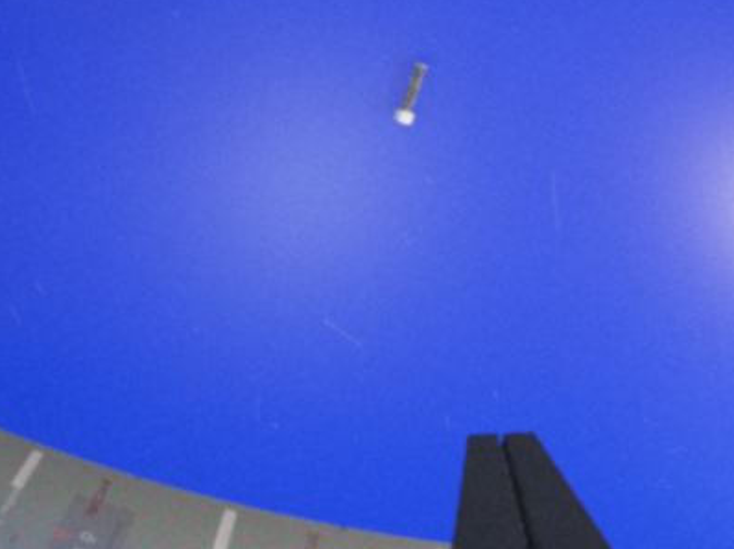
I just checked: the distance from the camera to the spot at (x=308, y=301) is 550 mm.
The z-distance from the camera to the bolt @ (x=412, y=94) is 446 mm.
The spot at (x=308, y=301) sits 550 mm from the camera.
